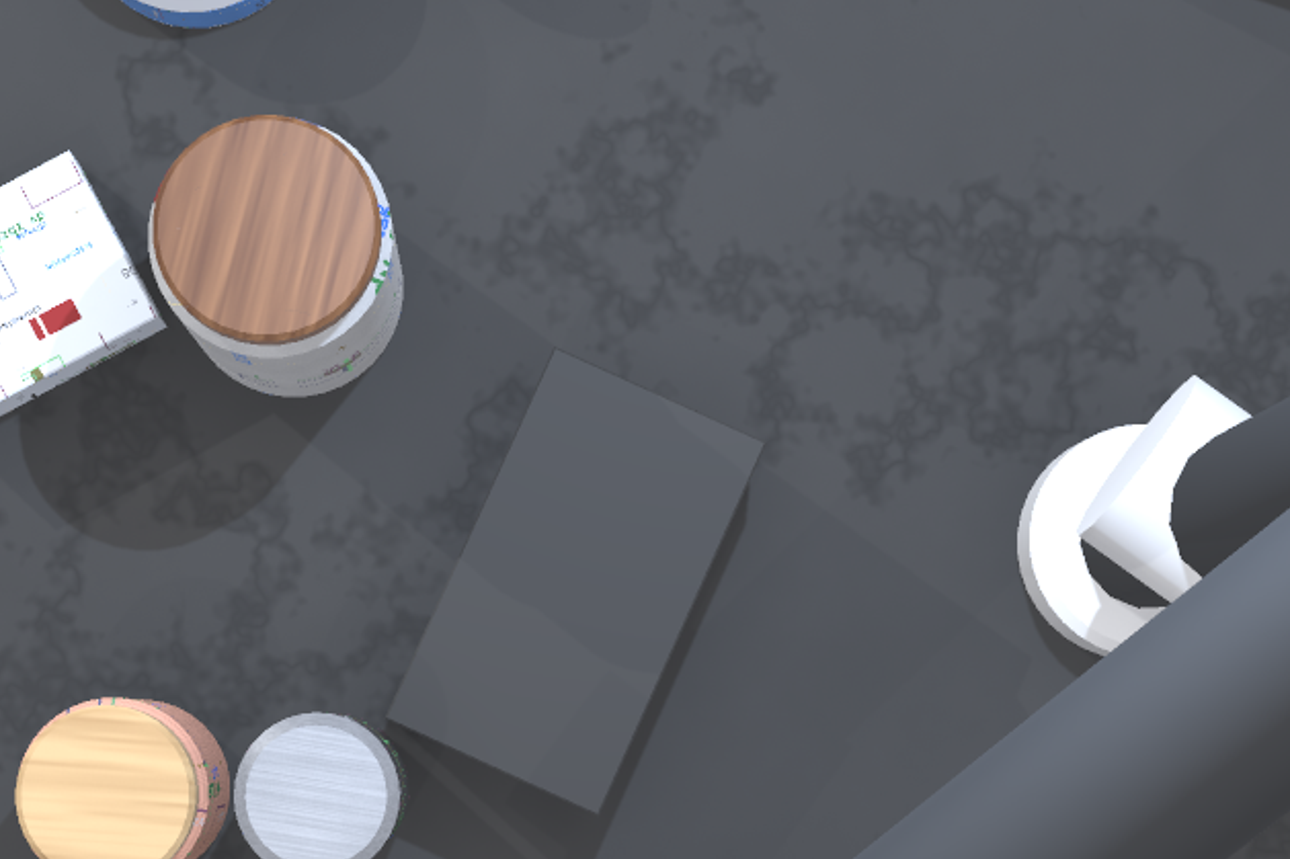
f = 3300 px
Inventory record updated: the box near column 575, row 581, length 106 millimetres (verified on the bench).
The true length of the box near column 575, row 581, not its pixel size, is 106 millimetres.
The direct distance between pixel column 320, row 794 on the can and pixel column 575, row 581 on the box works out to 98 millimetres.
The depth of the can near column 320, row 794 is 800 millimetres.
